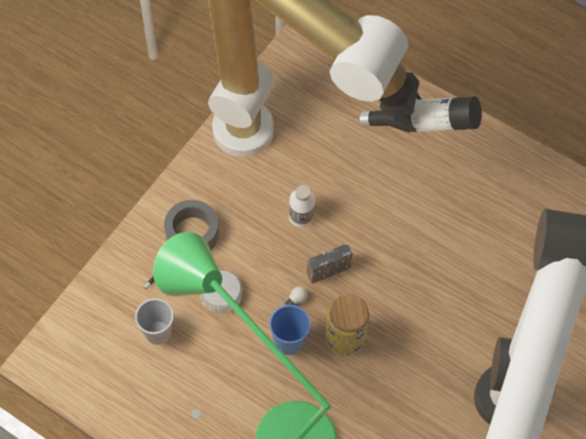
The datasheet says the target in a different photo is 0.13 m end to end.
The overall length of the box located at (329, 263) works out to 0.1 m.
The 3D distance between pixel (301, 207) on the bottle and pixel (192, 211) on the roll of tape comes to 0.2 m.
